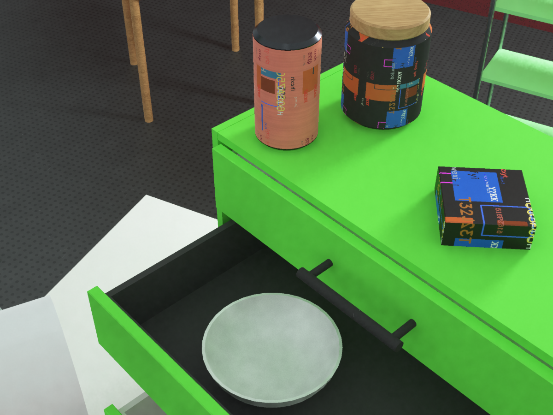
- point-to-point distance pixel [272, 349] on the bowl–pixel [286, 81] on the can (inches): 11.3
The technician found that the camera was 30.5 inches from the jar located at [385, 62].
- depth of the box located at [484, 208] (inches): 27.3
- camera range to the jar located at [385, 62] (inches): 30.5
